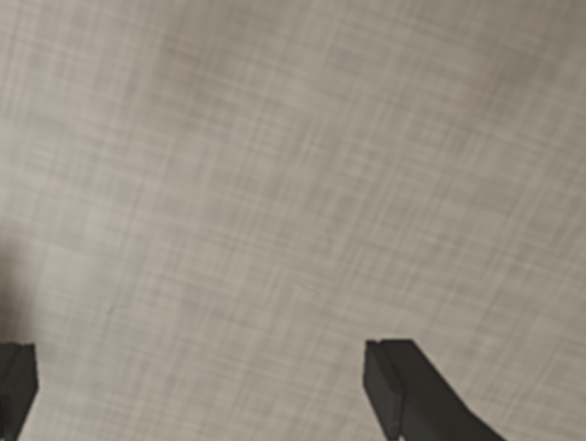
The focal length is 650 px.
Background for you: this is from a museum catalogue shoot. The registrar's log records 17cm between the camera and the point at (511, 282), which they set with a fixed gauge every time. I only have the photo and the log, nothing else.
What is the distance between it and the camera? 17cm
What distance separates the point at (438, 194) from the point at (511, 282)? 3cm
